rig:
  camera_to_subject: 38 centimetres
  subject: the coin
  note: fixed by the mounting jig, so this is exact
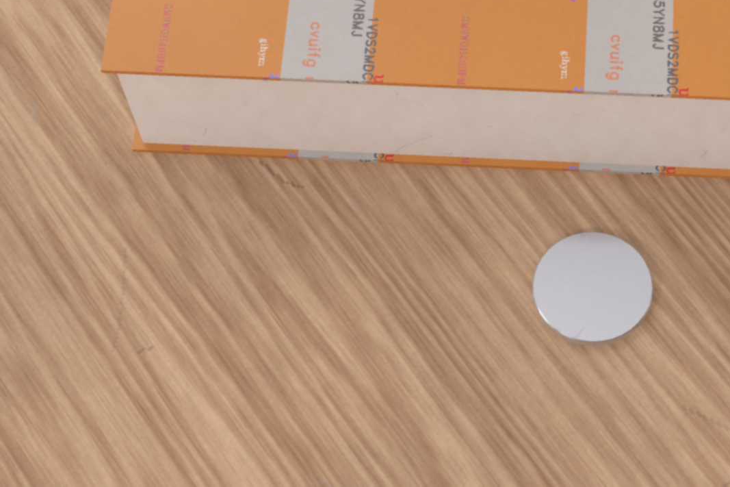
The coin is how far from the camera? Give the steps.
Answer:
Distance = 38.0 cm (from the question)
No estimate is needed, so the answer is 38.0 cm.
